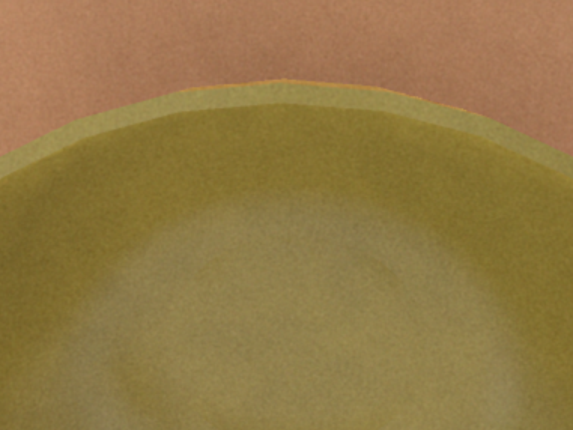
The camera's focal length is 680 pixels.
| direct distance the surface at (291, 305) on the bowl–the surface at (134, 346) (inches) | 1.8 |
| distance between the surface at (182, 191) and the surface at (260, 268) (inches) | 1.3 |
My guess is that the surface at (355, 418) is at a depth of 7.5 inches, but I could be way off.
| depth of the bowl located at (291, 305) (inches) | 7.4 |
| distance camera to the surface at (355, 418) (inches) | 8 |
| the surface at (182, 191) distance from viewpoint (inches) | 6.4 |
